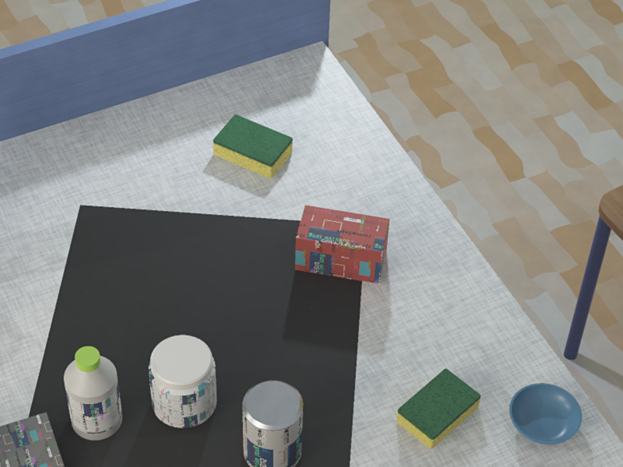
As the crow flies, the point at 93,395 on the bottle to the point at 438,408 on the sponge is 0.44 m.
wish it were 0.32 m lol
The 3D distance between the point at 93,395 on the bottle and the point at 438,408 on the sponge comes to 0.44 m.
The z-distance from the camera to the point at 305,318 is 2 m.
